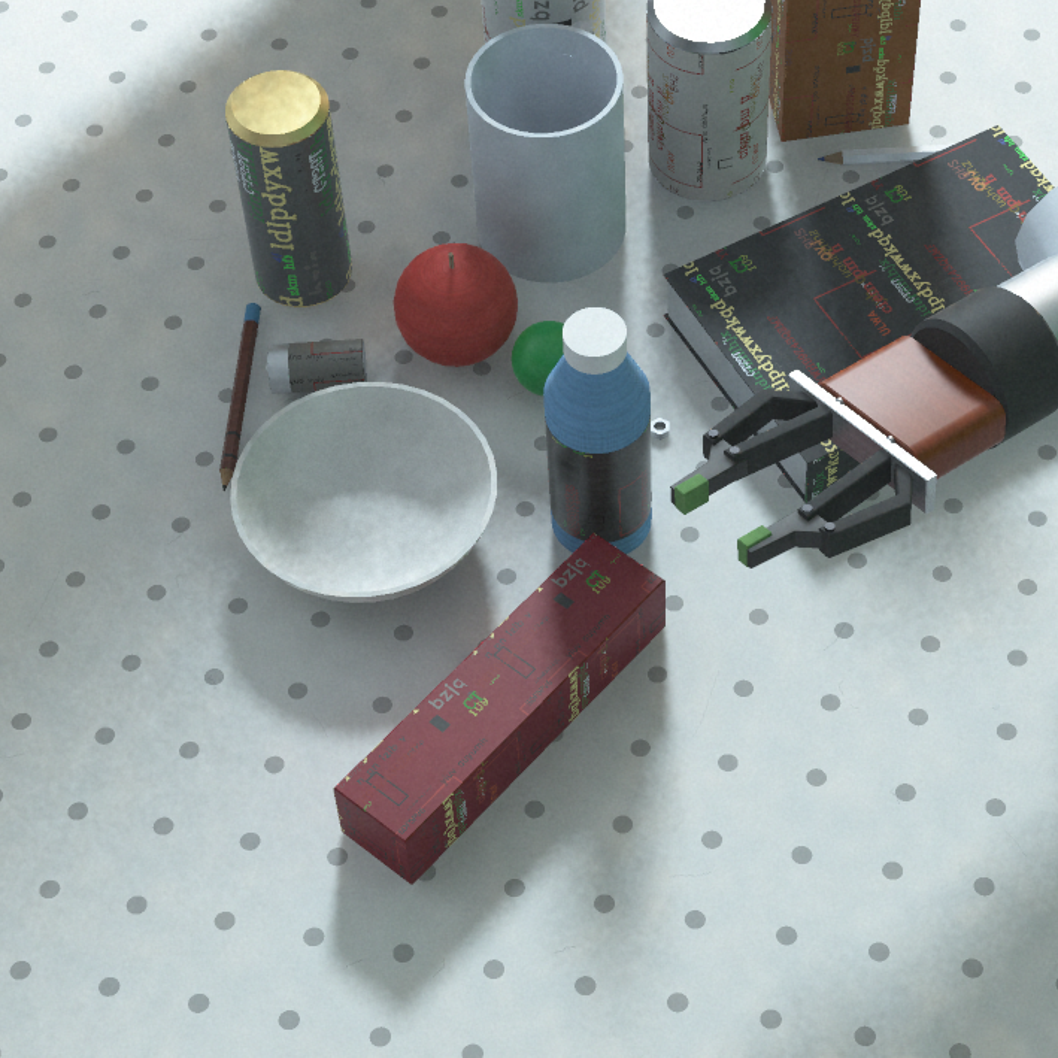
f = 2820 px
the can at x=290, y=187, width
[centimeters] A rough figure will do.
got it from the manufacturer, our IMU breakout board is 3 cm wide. approximately 5 cm
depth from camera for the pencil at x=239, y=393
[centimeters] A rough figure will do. approximately 148 cm
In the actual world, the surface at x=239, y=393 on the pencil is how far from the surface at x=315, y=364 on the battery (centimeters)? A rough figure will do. approximately 4 cm
